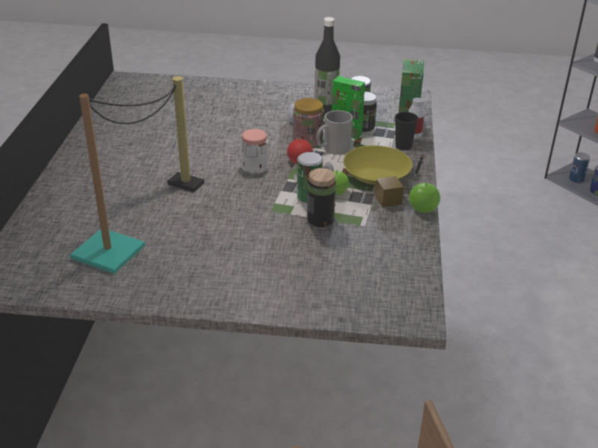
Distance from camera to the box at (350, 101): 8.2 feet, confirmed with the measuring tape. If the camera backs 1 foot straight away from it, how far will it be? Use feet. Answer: 9.2 feet
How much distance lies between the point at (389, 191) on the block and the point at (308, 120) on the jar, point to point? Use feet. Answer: 1.3 feet
